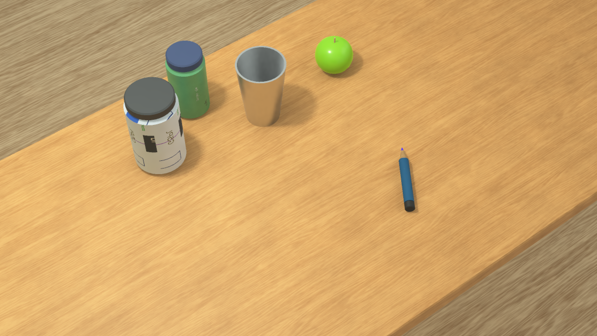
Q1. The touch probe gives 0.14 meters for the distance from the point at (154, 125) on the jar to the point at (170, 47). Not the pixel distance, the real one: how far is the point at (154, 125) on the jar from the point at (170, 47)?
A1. Based on your figure, 0.14 meters.

